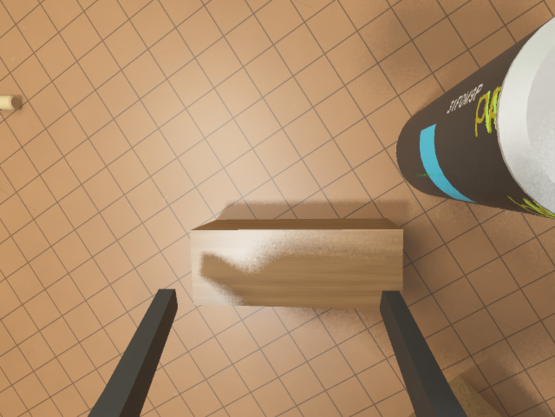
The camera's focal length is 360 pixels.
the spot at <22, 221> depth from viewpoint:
0.25m
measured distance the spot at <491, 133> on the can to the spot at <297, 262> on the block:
0.11m
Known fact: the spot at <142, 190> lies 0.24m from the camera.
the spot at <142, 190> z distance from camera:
0.24m
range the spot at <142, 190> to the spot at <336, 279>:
0.14m
